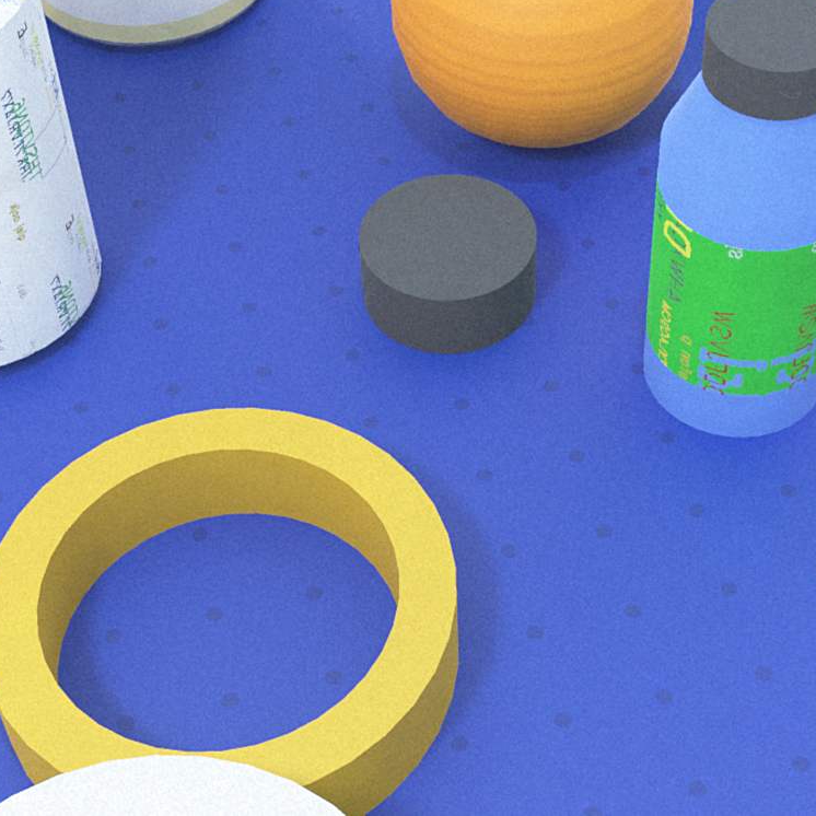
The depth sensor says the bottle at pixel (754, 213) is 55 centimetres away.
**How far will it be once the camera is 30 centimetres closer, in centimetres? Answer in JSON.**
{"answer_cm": 25}

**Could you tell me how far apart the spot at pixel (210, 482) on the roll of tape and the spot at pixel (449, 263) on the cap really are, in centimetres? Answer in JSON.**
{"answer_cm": 11.4}

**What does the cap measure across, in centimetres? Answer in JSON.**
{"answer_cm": 6}

